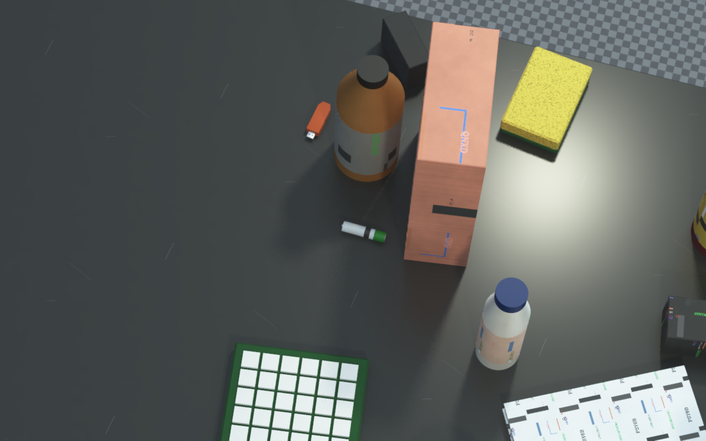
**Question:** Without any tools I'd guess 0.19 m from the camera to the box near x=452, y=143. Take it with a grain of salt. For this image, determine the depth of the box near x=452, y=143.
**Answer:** About 1.79 m

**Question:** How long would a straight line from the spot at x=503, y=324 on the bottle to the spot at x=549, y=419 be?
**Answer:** About 0.12 m

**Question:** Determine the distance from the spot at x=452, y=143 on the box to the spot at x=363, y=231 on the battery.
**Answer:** About 0.22 m

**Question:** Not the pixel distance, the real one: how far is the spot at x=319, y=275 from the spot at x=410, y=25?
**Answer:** About 0.28 m

